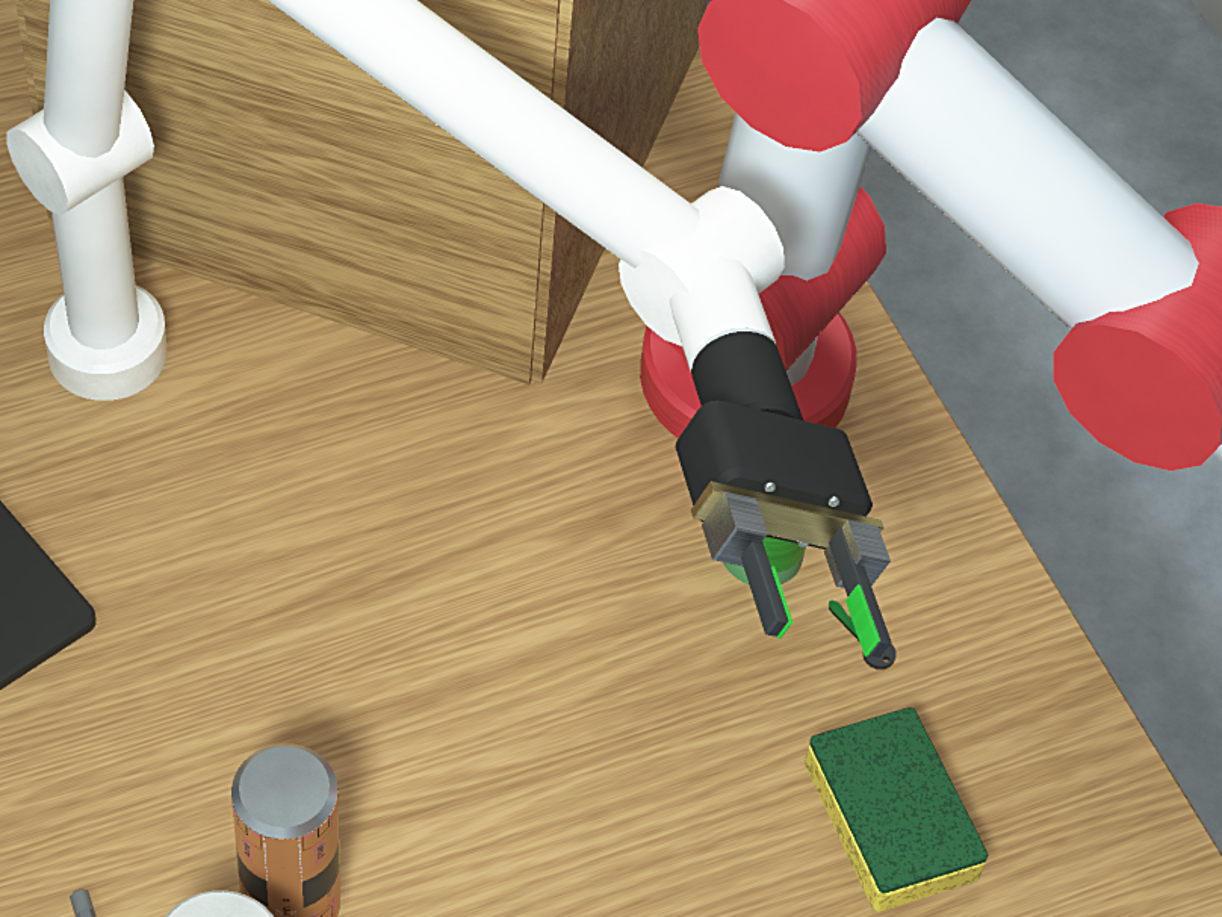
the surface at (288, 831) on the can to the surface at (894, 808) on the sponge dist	0.35 m
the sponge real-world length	0.1 m
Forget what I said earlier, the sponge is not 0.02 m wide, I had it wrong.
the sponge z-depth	1.43 m
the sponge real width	0.07 m
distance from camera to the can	1.3 m
